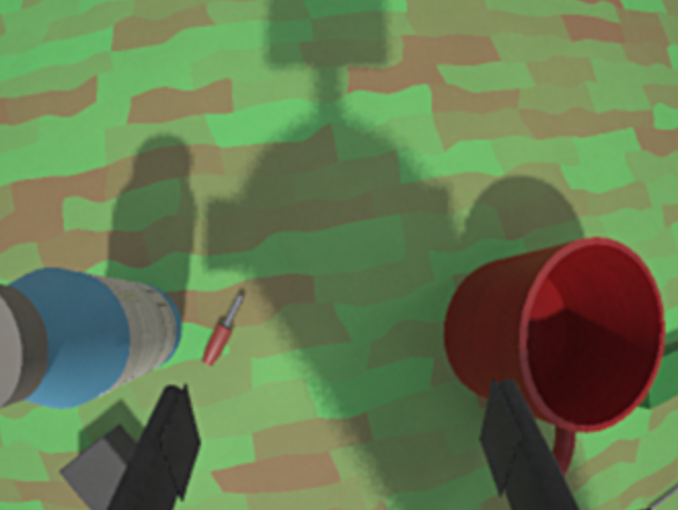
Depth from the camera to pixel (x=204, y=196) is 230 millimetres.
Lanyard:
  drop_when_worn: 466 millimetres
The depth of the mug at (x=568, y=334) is 243 millimetres.
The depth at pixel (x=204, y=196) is 230 millimetres.
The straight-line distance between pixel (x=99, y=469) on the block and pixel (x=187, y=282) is 105 millimetres.
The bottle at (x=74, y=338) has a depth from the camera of 106 millimetres.
